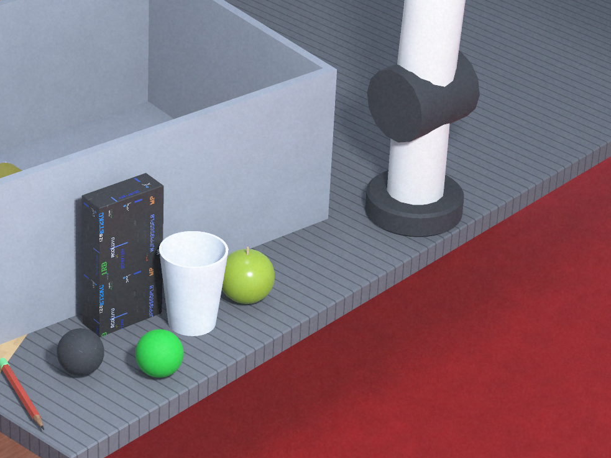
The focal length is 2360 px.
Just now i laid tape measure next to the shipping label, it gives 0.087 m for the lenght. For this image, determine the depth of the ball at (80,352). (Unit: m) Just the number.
2.7
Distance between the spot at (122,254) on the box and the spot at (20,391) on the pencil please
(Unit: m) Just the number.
0.2
